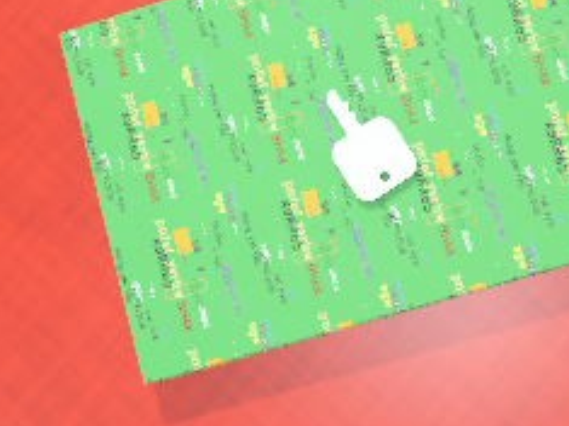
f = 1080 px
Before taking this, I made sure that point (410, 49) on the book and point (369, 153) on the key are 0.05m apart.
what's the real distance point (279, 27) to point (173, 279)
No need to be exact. It comes to 0.12m.
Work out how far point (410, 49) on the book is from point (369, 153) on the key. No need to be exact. It comes to 0.05m.
